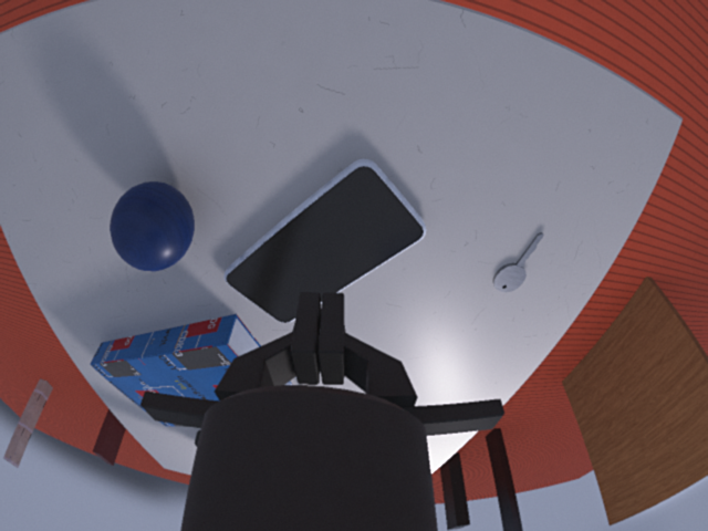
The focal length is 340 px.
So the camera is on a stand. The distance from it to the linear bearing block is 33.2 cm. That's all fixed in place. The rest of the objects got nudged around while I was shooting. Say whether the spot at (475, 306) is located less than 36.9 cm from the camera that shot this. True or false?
true
